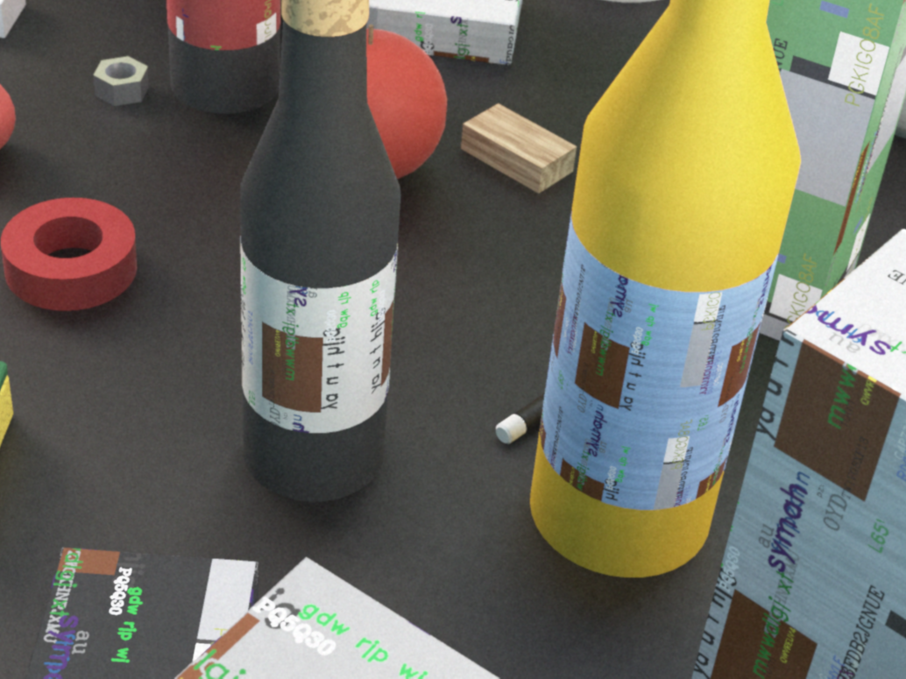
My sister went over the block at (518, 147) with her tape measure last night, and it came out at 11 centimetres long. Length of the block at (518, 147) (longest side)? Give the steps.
Real size = 11.0 cm (given)
Answer: 11.0 cm
